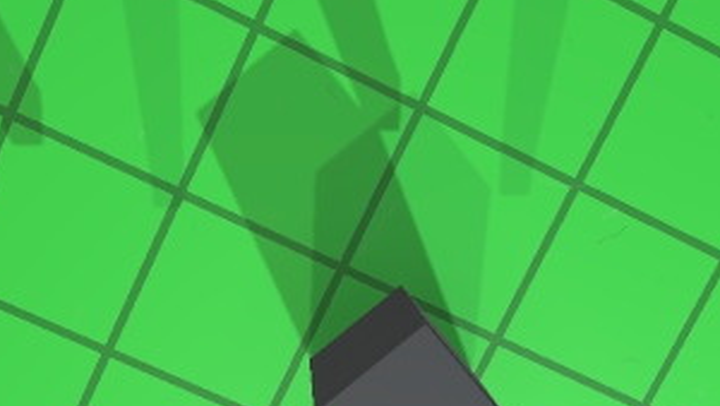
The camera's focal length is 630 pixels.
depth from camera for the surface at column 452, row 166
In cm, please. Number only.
17.9
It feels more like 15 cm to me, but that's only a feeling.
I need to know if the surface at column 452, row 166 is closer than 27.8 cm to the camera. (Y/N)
Y.
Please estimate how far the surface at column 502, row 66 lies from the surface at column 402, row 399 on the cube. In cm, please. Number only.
9.3
